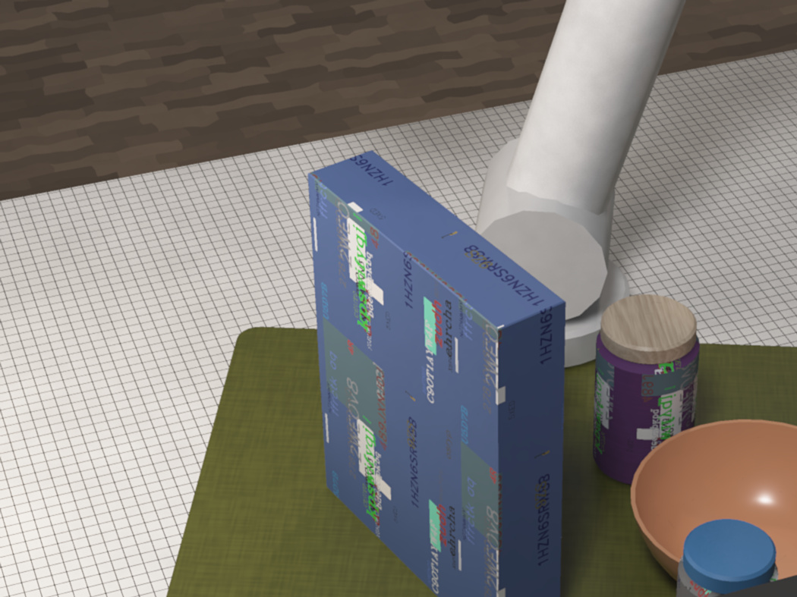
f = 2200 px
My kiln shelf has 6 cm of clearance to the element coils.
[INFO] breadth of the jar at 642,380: 7 cm
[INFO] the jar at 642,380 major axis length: 12 cm
